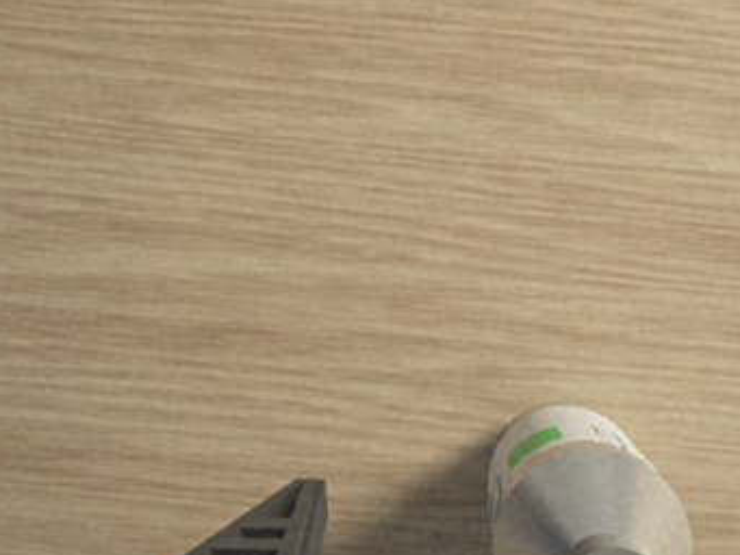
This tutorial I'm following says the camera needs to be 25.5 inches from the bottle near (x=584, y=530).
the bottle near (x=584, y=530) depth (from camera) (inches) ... 9.8
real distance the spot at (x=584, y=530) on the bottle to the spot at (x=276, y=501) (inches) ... 6.1
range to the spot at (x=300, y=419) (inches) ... 15.4
